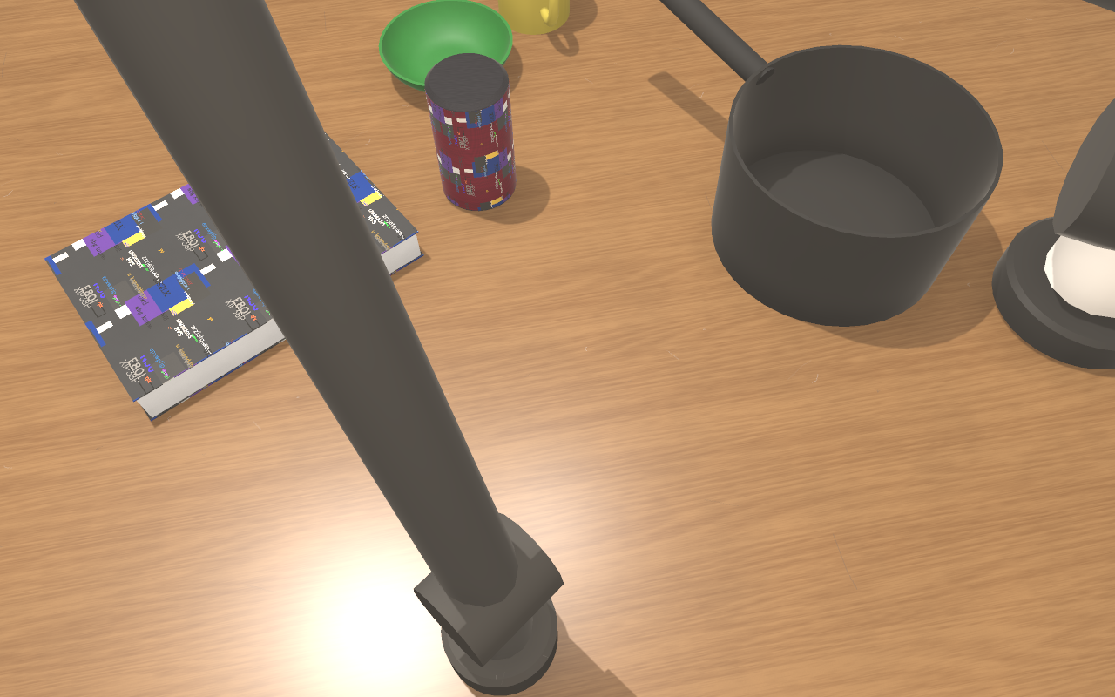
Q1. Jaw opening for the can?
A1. 6.2 centimeters

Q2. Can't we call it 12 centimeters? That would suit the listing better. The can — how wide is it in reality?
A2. 6.2 centimeters

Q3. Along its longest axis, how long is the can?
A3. 13.1 centimeters

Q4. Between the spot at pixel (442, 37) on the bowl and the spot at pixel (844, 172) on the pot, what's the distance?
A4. 41.8 centimeters

